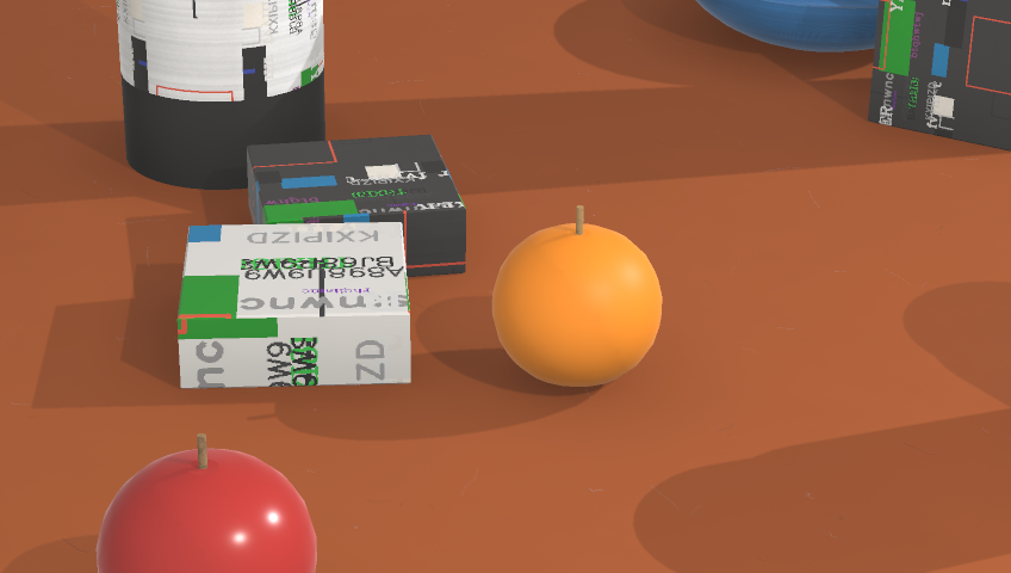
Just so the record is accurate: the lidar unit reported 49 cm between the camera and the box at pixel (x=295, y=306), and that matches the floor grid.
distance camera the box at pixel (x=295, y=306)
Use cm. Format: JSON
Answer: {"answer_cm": 49}
